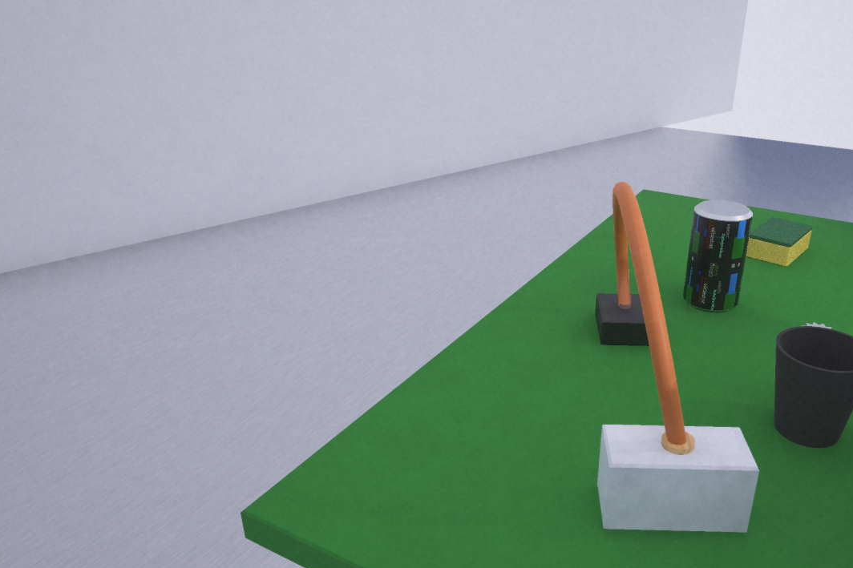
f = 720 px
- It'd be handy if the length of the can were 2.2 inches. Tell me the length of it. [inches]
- 5.2 inches
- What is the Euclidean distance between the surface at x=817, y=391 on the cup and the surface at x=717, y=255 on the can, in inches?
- 10.3 inches
